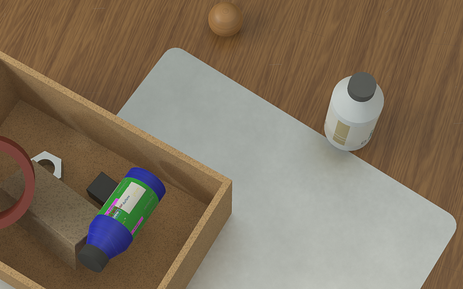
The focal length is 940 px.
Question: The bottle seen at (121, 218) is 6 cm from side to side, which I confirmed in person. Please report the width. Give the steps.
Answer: True size ≈ 6.0 cm (from the question)
So the width is 6.0 cm.
